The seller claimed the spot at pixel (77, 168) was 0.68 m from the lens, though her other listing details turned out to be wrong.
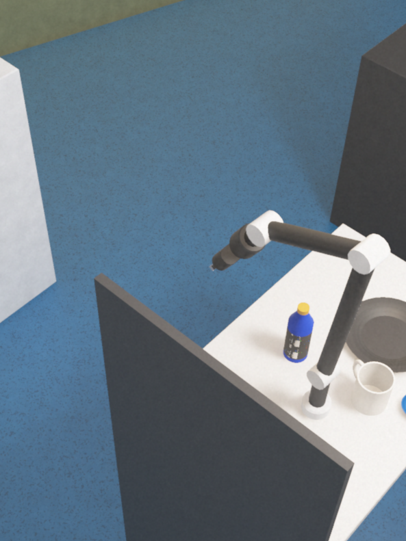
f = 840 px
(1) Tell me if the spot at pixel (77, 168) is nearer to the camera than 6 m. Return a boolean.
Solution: true
